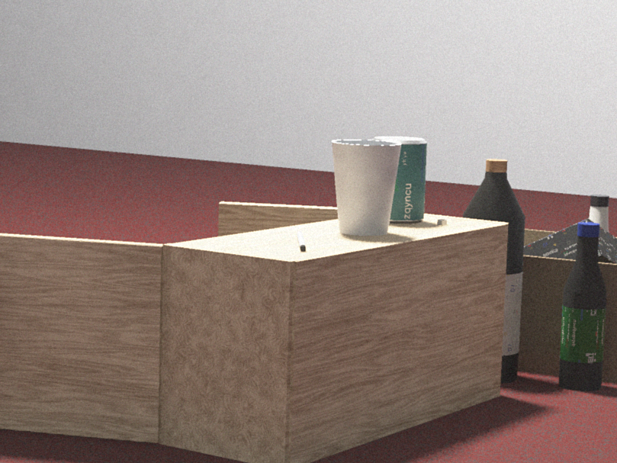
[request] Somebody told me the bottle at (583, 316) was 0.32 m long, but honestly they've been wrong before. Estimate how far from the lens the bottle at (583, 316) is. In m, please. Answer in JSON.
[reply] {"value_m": 2.38}
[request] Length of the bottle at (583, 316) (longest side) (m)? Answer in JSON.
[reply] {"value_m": 0.23}
